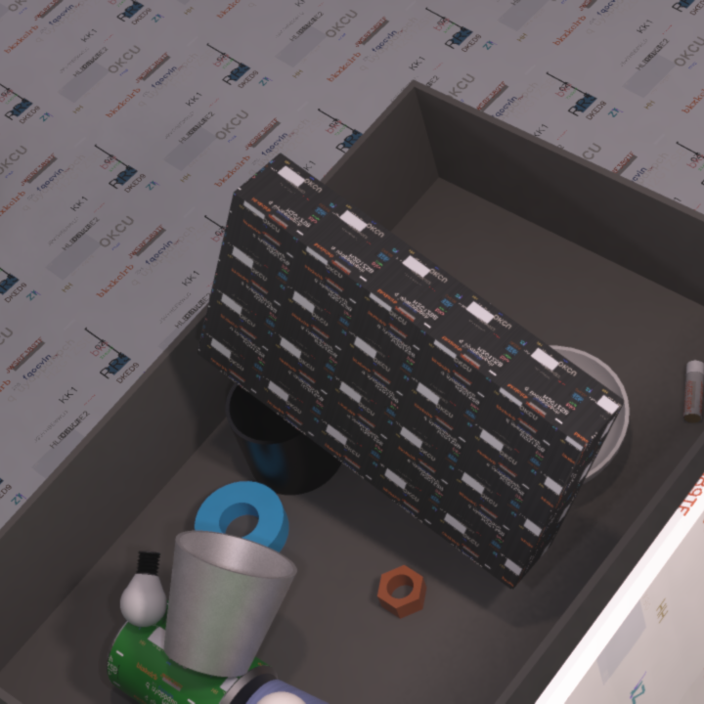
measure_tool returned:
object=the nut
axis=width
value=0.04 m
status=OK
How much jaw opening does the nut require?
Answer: 0.04 m wide.
